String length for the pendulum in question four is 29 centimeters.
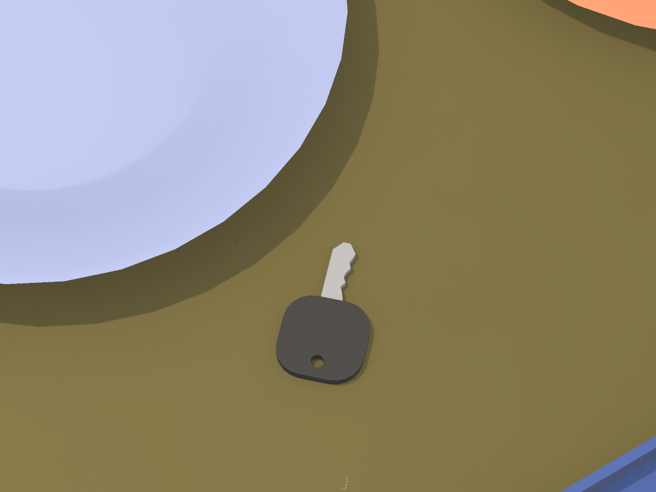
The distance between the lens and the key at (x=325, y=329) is 80 centimeters.
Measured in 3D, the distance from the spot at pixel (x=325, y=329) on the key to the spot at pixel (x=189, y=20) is 11.3 centimeters.
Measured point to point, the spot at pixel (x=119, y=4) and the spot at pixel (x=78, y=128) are 4.6 centimeters apart.
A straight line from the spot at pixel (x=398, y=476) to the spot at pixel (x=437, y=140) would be 11.1 centimeters long.
